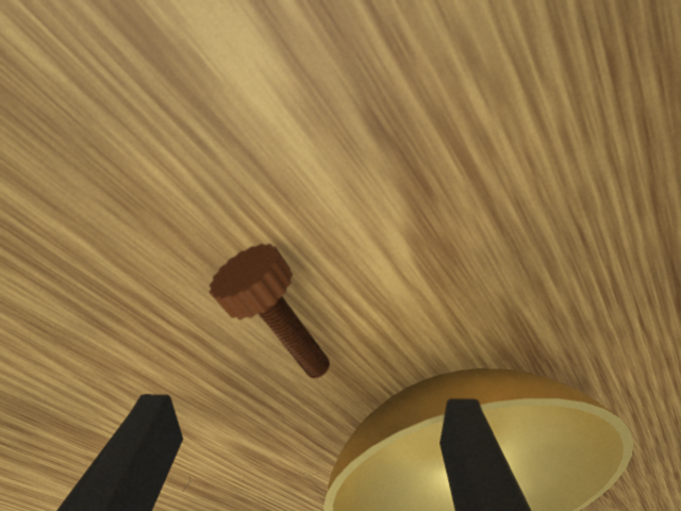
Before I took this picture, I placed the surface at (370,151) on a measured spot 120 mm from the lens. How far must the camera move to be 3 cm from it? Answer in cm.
9
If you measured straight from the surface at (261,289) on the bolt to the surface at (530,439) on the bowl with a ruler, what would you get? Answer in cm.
18.2
